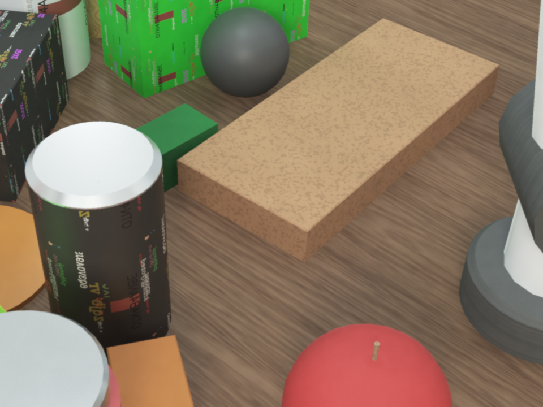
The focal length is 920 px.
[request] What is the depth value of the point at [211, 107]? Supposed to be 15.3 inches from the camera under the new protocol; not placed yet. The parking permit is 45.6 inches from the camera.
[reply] 27.2 inches
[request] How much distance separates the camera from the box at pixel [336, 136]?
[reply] 24.5 inches
